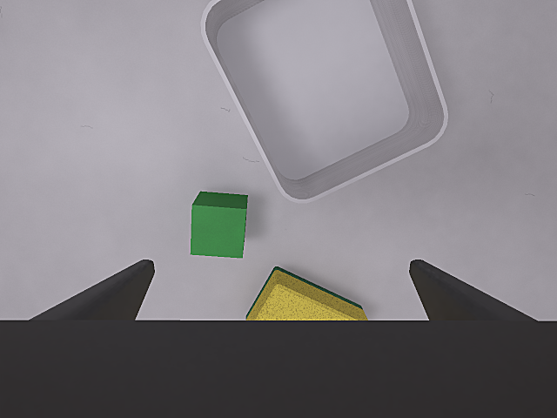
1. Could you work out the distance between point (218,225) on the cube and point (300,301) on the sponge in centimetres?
Around 9 cm.
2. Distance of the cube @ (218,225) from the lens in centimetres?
Its depth is about 27 cm.
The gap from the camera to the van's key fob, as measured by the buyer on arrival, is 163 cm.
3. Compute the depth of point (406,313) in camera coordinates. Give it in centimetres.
I'd estimate 34 cm.
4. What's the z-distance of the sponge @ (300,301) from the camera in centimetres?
The camera is 30 cm from the sponge @ (300,301).
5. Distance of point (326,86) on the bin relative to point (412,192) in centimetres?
I'd say 11 cm.
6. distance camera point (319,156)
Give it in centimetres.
29 cm or so.
